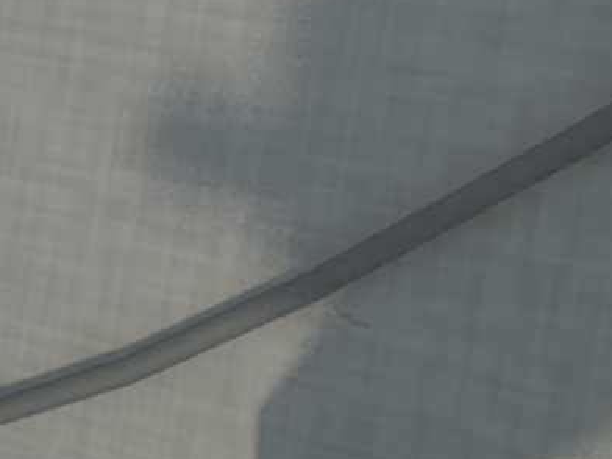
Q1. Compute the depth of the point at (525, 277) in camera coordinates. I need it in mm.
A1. 113

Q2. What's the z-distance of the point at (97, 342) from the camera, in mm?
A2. 135

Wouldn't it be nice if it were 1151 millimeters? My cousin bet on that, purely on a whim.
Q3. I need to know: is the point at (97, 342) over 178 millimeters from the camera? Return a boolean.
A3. false

